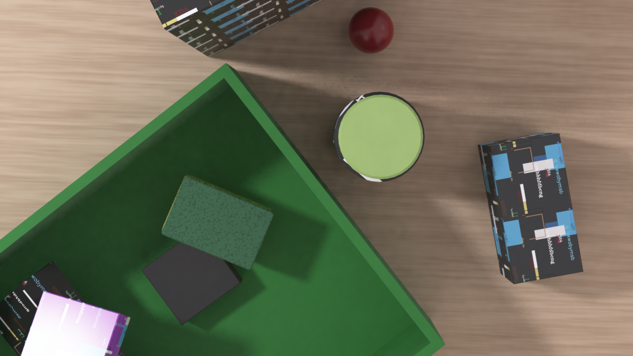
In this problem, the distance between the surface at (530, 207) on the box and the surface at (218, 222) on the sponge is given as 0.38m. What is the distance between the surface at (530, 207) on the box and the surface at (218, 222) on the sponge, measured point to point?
0.38m.

